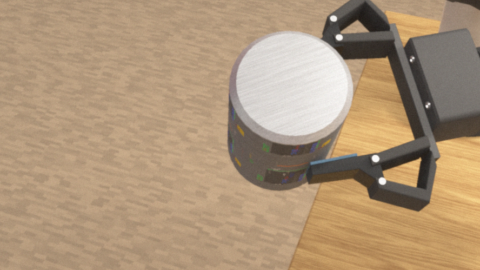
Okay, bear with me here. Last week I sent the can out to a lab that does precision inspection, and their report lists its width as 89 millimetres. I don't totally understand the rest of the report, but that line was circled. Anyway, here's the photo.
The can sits 463 millimetres from the camera.
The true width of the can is 89 millimetres.
